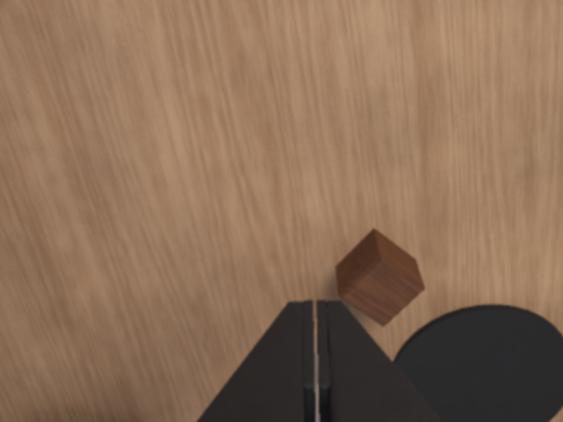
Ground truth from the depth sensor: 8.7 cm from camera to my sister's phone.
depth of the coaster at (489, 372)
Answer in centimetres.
~31 cm

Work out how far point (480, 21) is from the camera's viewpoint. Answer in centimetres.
~23.7 cm

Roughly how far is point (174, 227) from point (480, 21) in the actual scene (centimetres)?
~15 cm

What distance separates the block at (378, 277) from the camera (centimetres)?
~26 cm

